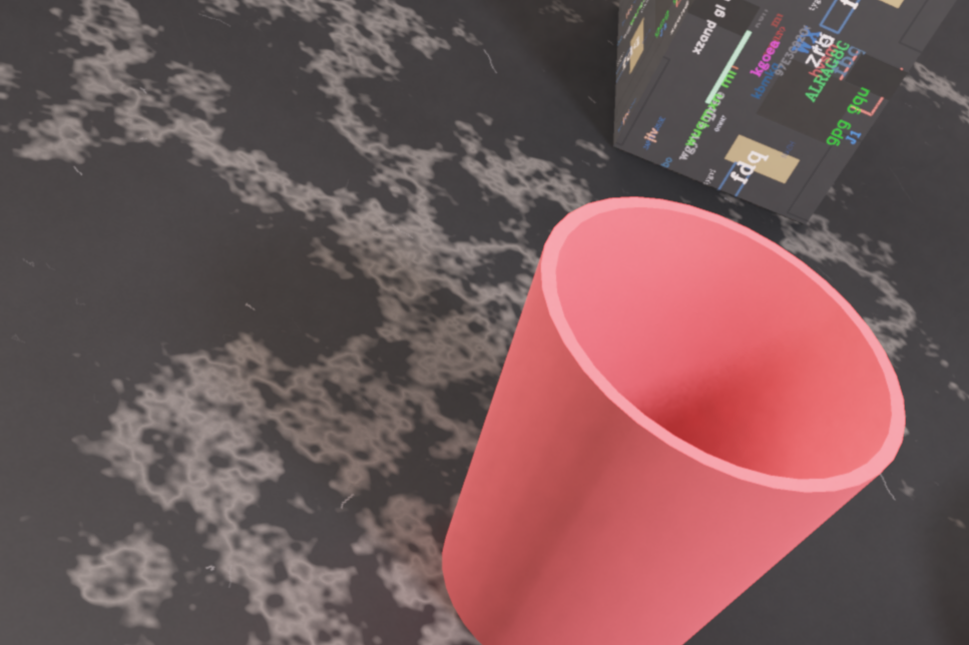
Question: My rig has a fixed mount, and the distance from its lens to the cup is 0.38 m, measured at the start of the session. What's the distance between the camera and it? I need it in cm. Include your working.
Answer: Distance from the camera = 38.0 cm (as stated)
So the depth is 38.0 cm.
